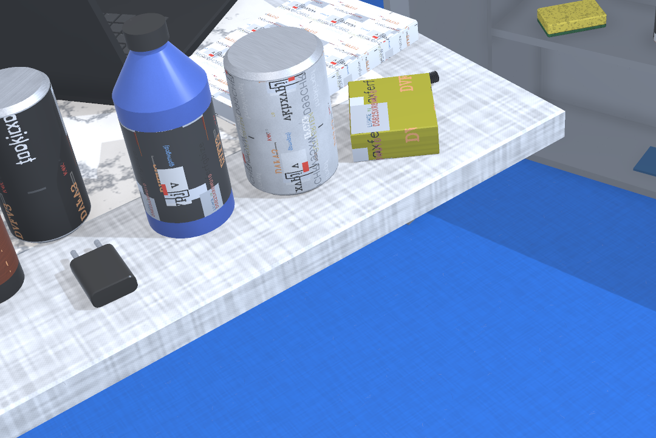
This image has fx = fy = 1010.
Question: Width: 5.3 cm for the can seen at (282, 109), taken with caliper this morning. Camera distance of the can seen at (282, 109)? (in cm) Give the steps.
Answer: Physical size ≈ 5.3 cm (your figure)
Edges: (235, 120), (330, 101)
Size in the image = sqrt((330 - 235)^2 + (120 - 101)^2) = 97 px
Depth = focal length * physical size / size in the image = 1010 * 5.3 / 97 = 55.2 cm
